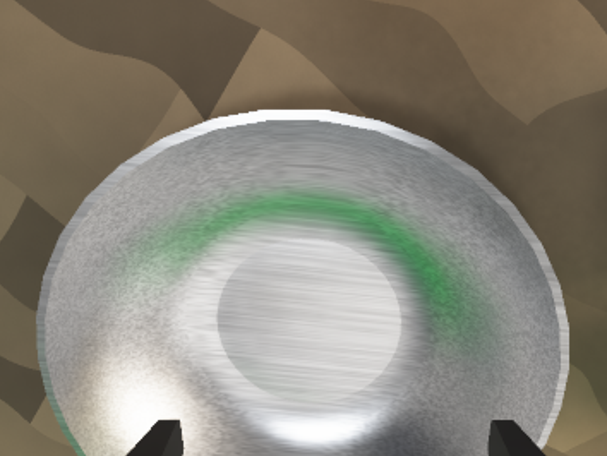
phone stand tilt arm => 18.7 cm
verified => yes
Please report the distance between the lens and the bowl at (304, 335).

Depth: 24.8 cm.

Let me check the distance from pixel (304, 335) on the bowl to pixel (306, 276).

My estimate is 2.8 cm.

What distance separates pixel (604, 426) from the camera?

Roughly 25.6 cm.

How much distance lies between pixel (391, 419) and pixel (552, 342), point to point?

I get 8.8 cm.

